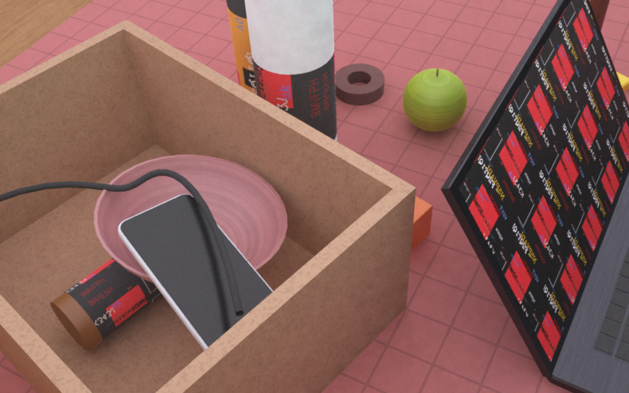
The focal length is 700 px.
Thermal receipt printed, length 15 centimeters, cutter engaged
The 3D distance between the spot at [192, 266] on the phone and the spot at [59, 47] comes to 60 centimeters.
